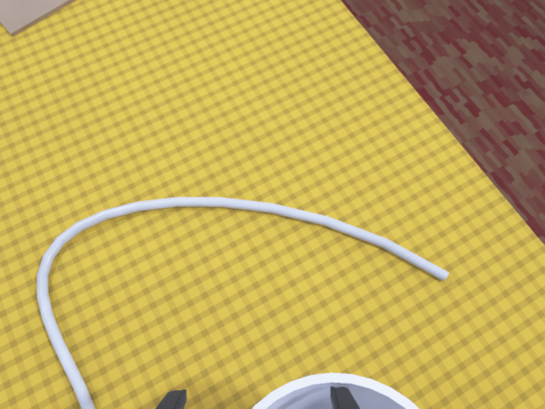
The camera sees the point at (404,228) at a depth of 27.5 cm.
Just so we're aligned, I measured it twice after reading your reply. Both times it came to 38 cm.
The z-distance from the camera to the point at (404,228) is 38 cm.
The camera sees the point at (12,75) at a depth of 43.8 cm.
